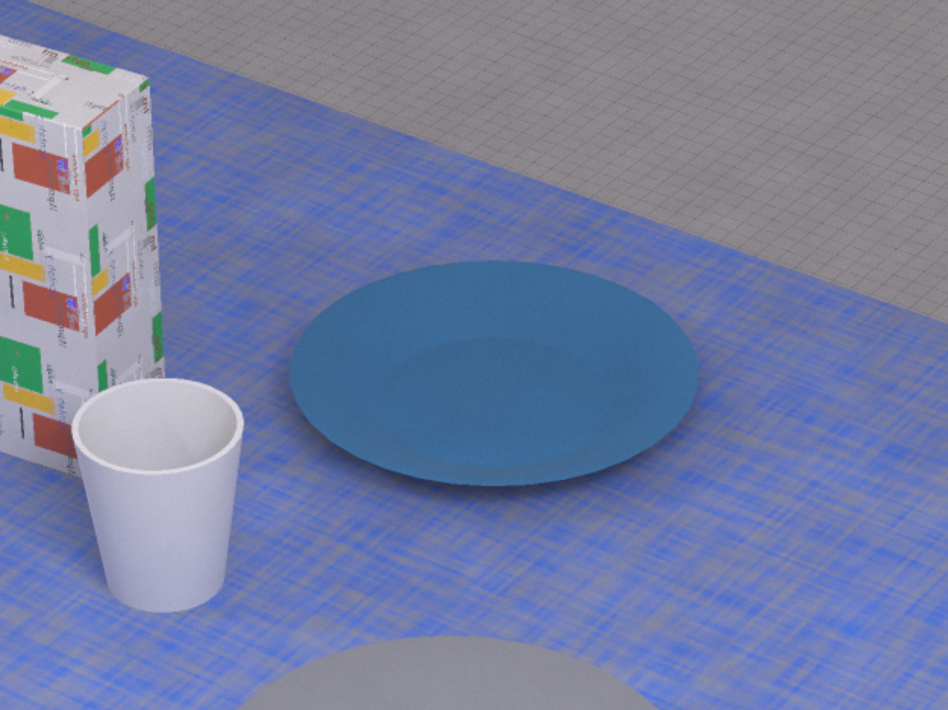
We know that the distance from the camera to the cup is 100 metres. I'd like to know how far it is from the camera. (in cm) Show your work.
100 metres can't be right, so I'll go by the picture.
Real span: about 6.8 cm
Edge pixels: (86, 485), (231, 503)
Apparent span = sqrt((231 - 86)^2 + (503 - 485)^2) = 146 px
Focal length: about 4030 px
Distance = focal length * real span / apparent span = 4030 * 6.8 / 146 = 187.7 cm
